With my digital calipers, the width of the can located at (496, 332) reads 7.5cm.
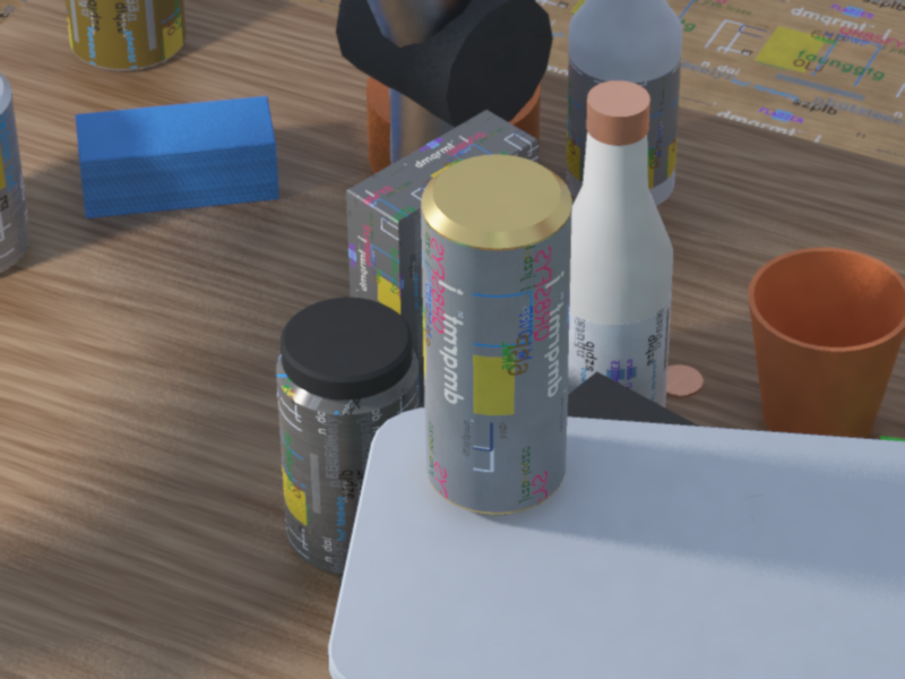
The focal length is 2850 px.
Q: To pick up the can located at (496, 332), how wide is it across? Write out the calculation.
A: True span ≈ 7.5 cm (as stated)
Answer: 7.5 cm
